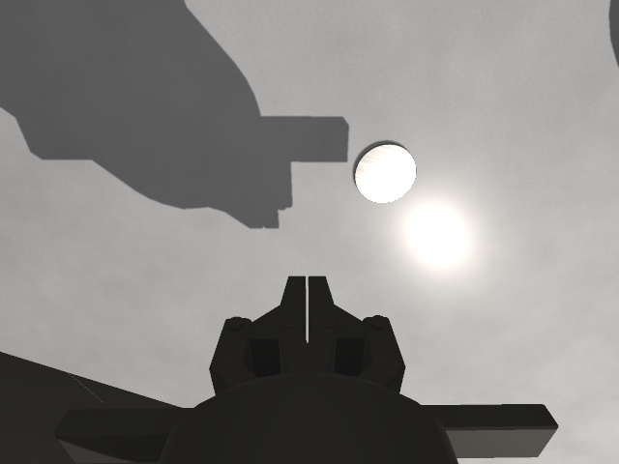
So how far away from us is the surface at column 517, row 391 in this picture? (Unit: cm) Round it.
20 cm
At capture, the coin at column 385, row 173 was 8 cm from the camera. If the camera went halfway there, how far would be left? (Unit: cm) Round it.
4 cm
